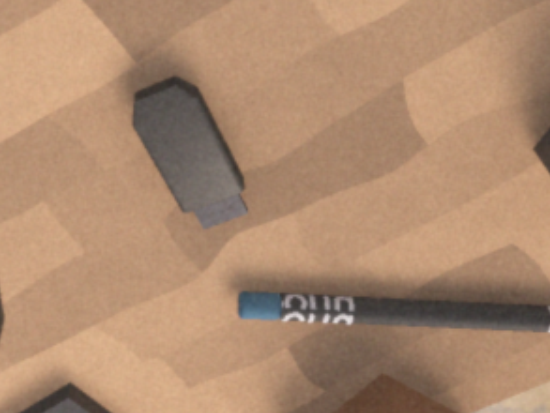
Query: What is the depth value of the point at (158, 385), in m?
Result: 0.287 m.
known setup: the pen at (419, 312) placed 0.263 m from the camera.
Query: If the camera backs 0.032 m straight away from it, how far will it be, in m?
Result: 0.295 m.
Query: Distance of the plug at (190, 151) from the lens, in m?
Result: 0.215 m.
